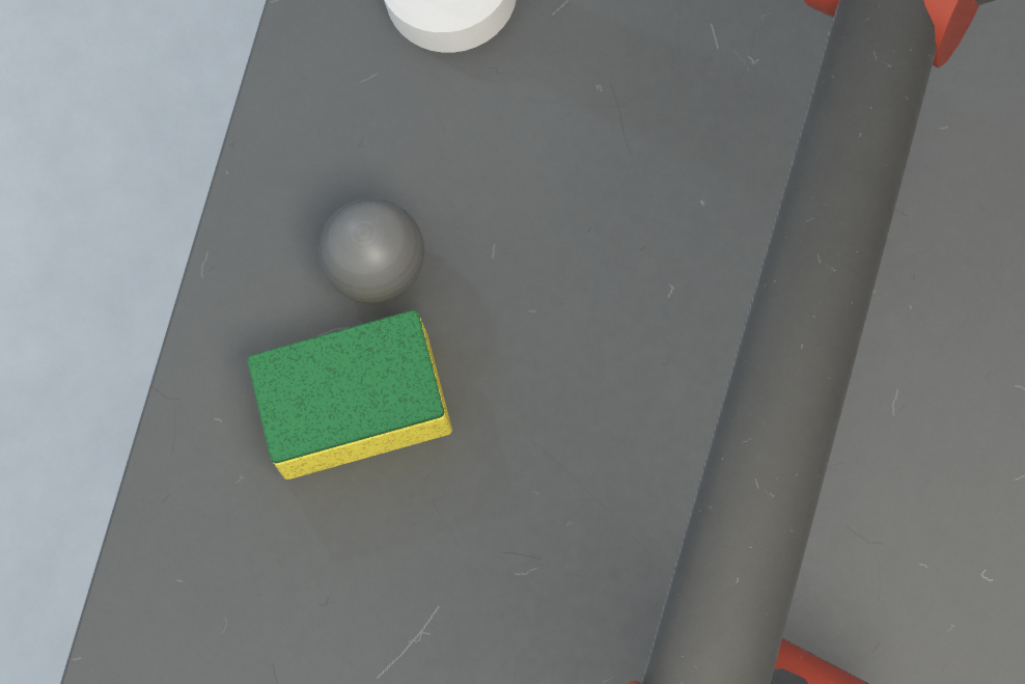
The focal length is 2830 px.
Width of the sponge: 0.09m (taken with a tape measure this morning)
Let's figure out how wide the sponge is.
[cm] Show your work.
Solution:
True span ≈ 9.0 cm, as given
There's nothing to calculate: the width is 9.0 cm.
